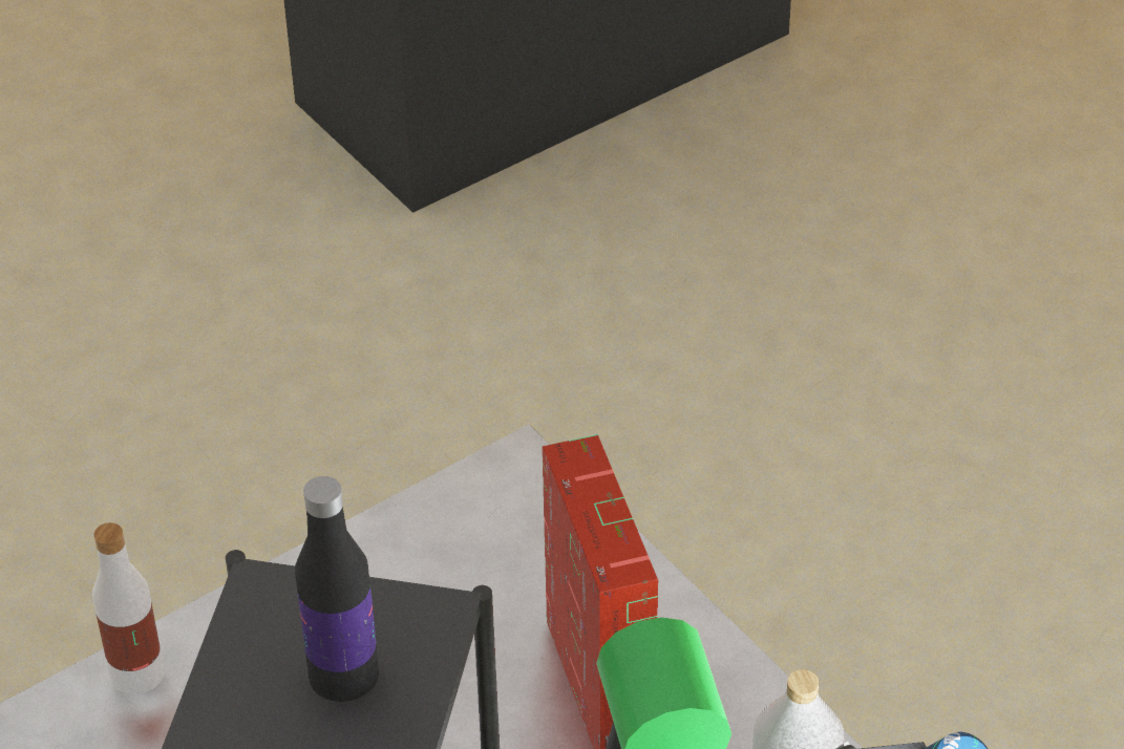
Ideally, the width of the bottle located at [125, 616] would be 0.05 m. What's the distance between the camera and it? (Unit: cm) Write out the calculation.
Real size: about 5.9 cm
Opposite edges: (95, 613), (150, 603)
Size in the image = sqrt((150 - 95)^2 + (613 - 603)^2) = 56 px
Focal length: about 2610 px
Distance = focal length * real size / size in the image = 2610 * 5.9 / 56 = 275.0 cm
